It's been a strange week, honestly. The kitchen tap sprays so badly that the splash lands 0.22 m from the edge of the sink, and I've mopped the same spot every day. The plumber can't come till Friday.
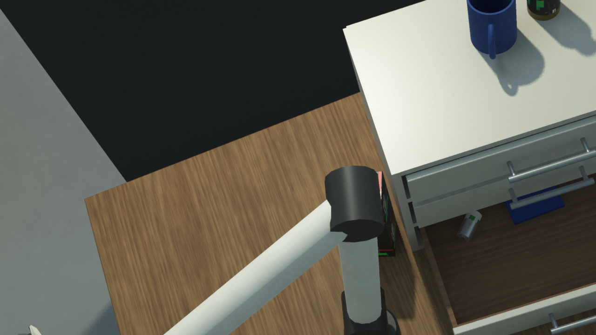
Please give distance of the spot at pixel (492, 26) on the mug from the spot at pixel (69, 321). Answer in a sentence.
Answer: The Euclidean distance from the spot at pixel (492, 26) on the mug to the spot at pixel (69, 321) measures 1.76 m.
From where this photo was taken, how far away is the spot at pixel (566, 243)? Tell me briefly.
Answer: The spot at pixel (566, 243) sits 1.98 m from the camera.
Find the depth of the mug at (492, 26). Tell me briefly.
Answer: The mug at (492, 26) sits 1.74 m from the camera.
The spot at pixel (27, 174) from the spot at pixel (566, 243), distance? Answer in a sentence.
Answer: The spot at pixel (27, 174) and the spot at pixel (566, 243) are 1.86 m apart.
